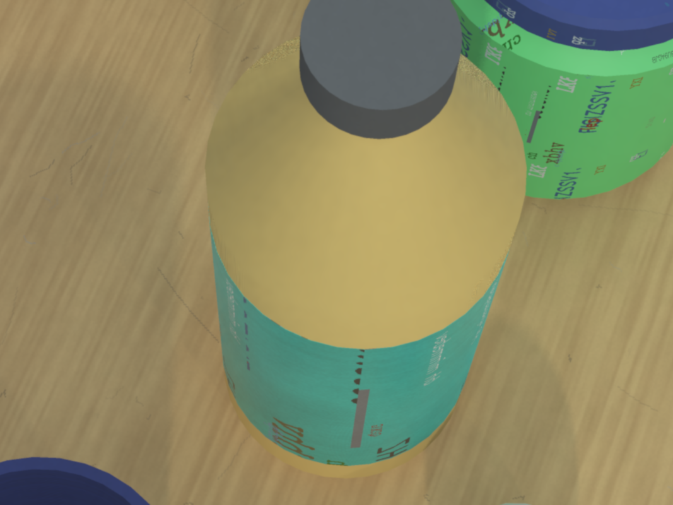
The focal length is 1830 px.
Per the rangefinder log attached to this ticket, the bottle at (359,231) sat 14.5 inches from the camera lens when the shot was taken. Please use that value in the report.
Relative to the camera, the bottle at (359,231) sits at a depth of 14.5 inches.
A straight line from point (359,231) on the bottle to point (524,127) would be 5.6 inches long.
